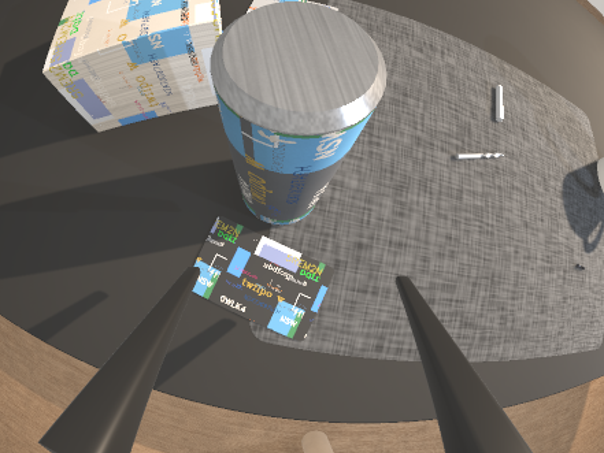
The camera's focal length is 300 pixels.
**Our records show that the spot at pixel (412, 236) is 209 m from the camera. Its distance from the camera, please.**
It looks closer to 209 millimeters, so I'd double-check that 209 m.

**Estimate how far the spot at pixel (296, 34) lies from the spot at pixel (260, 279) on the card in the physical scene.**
About 150 millimeters

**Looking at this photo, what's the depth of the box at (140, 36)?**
About 122 millimeters

